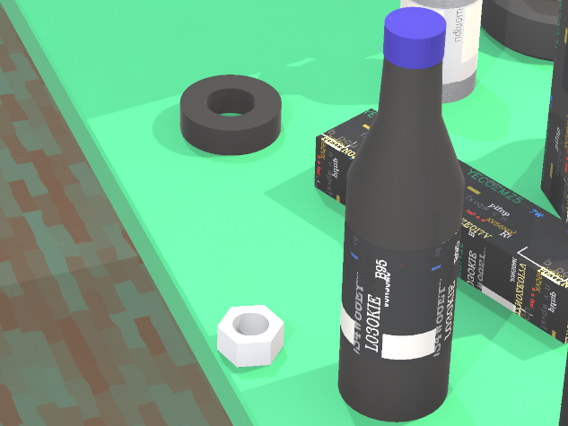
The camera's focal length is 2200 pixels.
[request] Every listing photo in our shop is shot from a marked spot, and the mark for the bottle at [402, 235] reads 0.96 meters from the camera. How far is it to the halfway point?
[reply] 0.48 meters
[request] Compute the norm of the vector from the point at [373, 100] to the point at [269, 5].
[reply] approx. 0.12 meters
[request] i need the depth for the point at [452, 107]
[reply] approx. 1.24 meters
